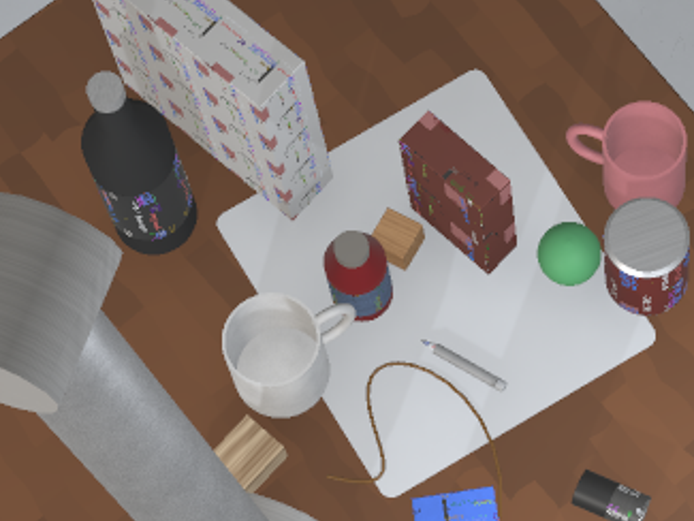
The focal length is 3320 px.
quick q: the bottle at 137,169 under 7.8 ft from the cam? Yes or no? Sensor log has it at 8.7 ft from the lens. No
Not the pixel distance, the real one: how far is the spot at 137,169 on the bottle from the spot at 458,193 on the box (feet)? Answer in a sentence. I get 0.8 ft.
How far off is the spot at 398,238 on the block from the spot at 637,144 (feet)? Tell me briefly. Straight line: 0.7 ft.
